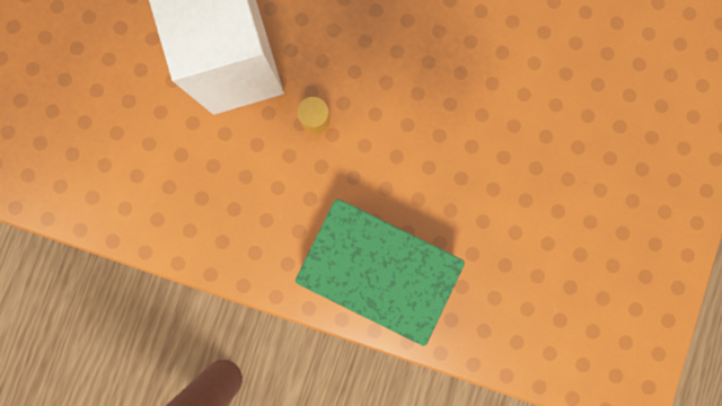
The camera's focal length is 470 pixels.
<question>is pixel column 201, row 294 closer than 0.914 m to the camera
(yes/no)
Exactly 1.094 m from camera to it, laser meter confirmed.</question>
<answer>No.</answer>
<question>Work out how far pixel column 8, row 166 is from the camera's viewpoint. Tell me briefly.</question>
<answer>0.354 m from the camera.</answer>
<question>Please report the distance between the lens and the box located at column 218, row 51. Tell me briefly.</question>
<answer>It's 0.277 m away.</answer>
